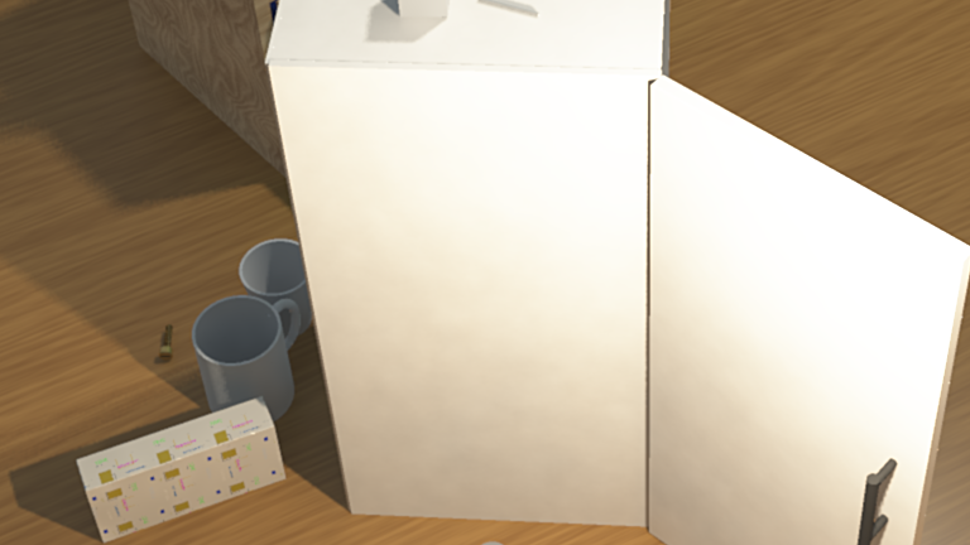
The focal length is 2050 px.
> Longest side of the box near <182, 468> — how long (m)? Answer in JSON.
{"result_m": 0.19}
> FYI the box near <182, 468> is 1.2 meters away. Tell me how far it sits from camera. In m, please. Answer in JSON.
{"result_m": 1.2}
